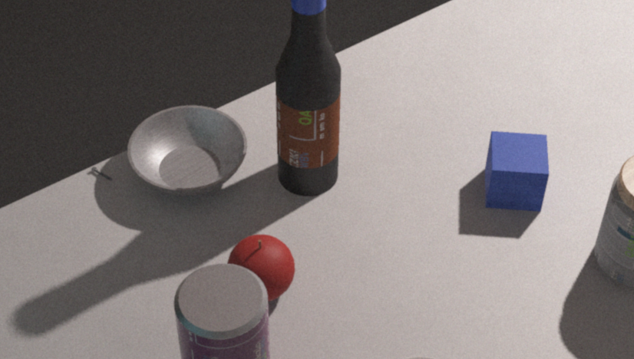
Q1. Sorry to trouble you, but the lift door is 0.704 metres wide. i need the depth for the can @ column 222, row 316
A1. 0.896 metres

